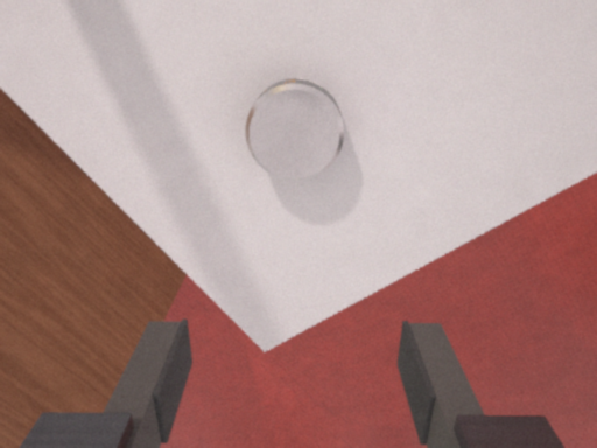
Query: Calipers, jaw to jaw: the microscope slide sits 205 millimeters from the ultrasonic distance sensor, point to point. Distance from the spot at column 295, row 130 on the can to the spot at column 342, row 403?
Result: 1433 millimeters.
